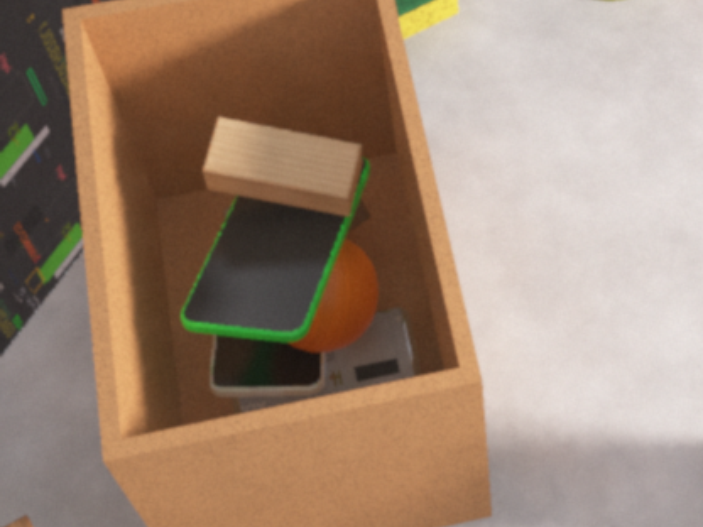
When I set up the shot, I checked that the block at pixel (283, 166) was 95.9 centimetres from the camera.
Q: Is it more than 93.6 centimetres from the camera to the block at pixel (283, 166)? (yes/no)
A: yes
